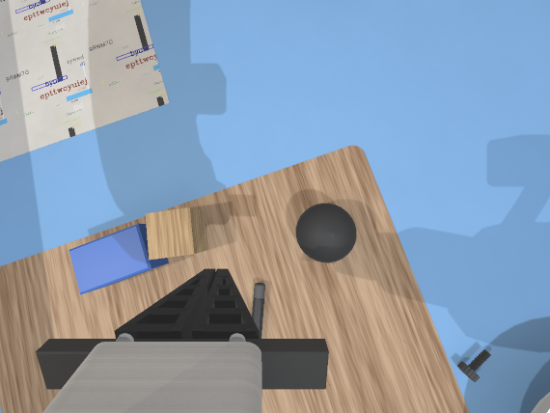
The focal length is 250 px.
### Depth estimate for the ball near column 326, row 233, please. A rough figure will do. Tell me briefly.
16 centimetres from the camera.

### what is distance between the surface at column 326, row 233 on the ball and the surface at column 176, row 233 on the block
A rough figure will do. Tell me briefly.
~10 centimetres

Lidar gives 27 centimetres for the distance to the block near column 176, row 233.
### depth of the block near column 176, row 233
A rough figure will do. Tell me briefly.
From what you told me, 27 centimetres.

